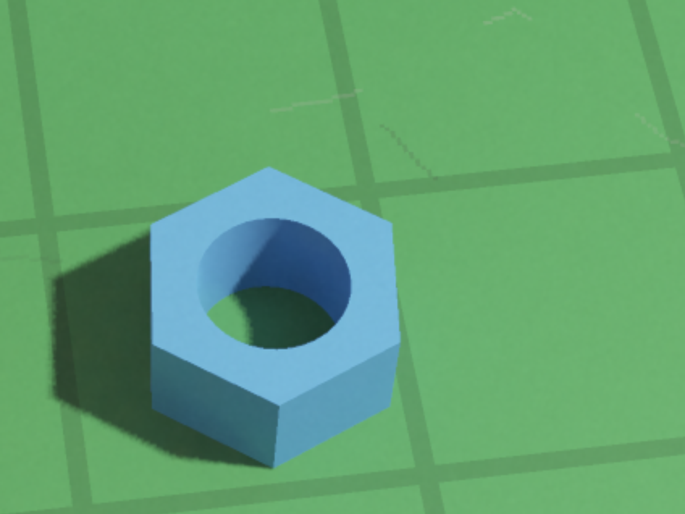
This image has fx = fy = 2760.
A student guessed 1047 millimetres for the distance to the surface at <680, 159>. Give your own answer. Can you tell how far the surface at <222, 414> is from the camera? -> 362 millimetres
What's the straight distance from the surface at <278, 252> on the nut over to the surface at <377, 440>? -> 29 millimetres
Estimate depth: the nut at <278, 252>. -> 375 millimetres
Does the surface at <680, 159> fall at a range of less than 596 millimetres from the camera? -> yes
